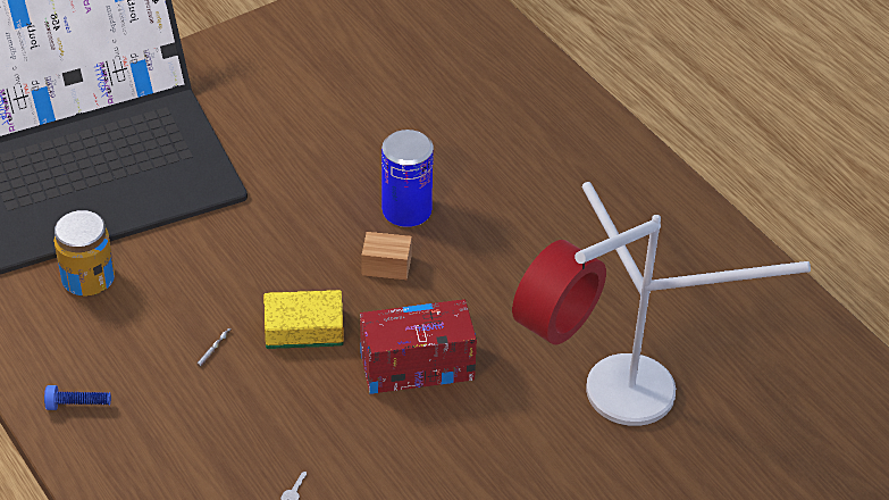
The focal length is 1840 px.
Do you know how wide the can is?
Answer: About 0.06 m.
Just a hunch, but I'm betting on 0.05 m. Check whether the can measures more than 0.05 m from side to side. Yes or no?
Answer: Yes.
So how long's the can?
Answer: About 0.13 m.
